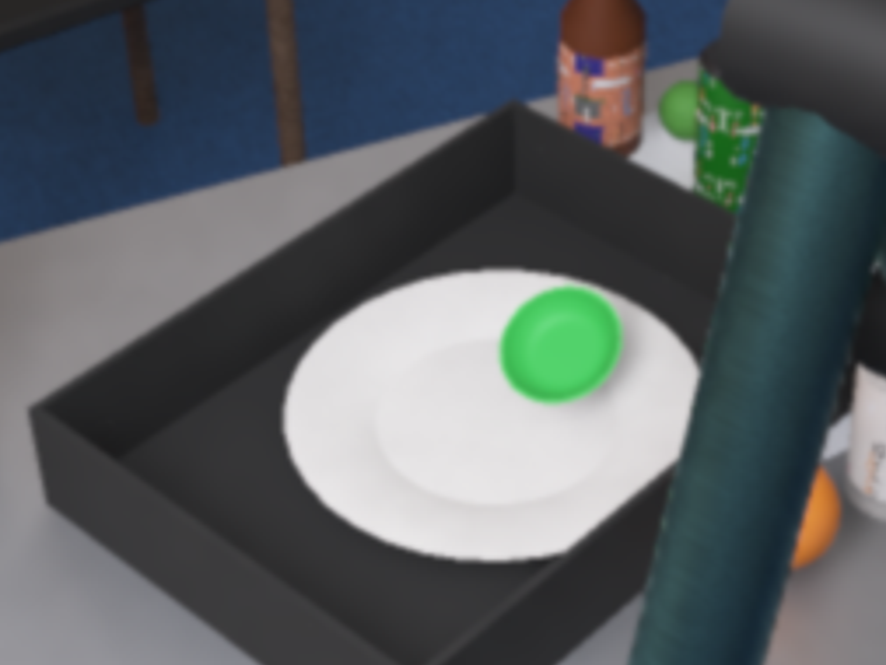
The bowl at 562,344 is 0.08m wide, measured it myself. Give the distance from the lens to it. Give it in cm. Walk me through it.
True span ≈ 8.0 cm (as stated)
Opposite edges: (502, 344), (618, 344)
Span in pixels = 618 - 502 = 116 px
Focal length ≈ 2270 px
Distance from the camera = focal length · true span / span in pixels = 2270 · 8.0 / 116 = 156.6 cm
